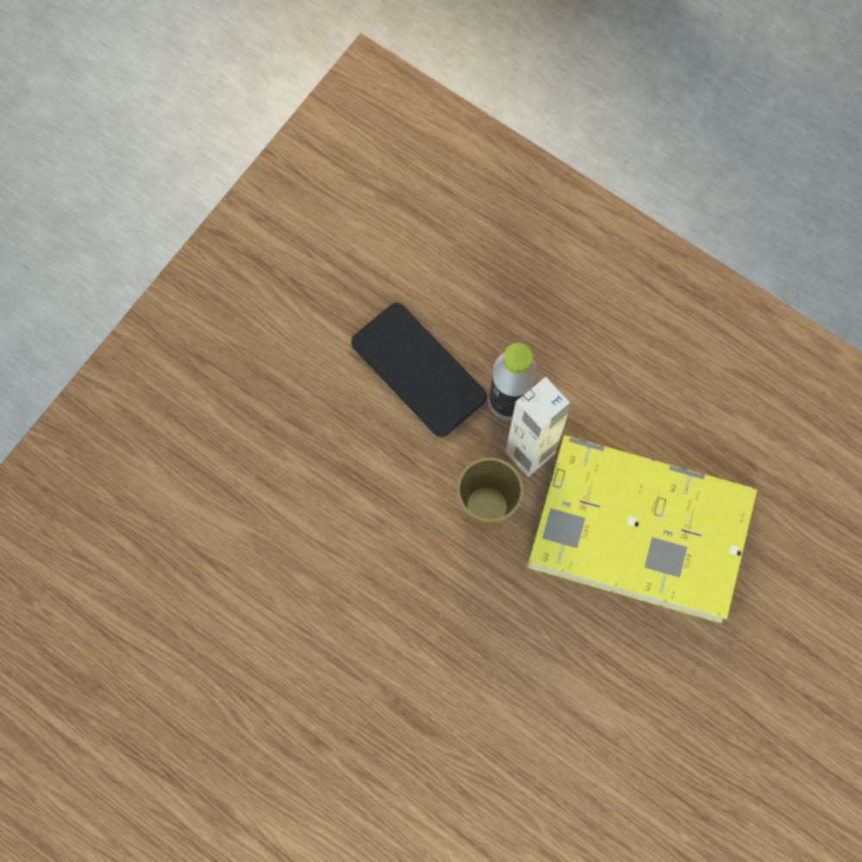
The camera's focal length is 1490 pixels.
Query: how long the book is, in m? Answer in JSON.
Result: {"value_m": 0.22}
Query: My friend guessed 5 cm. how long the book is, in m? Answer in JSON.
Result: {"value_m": 0.22}
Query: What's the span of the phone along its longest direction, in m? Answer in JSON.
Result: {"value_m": 0.16}
